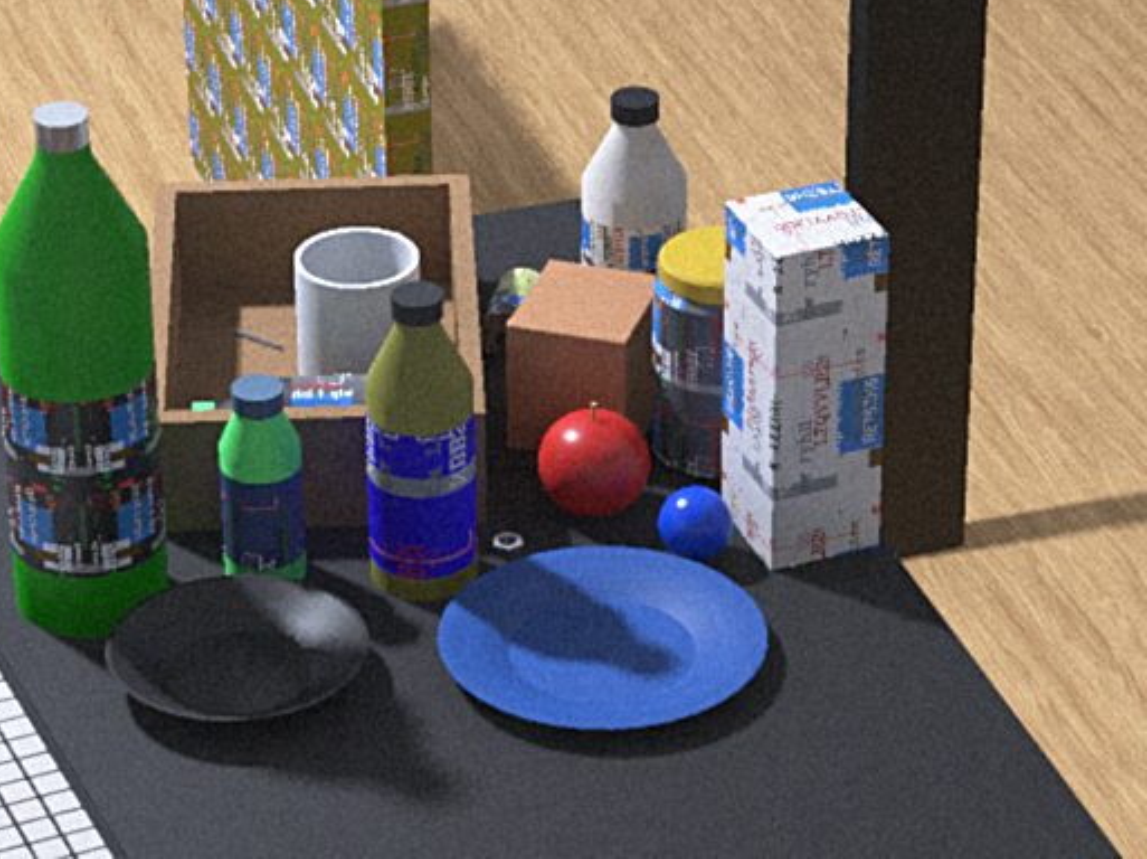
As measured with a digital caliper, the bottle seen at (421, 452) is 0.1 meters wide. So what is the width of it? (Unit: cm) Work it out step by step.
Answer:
Actual span ~ 10.0 cm, as given
There's nothing to calculate: the width is 10.0 cm.
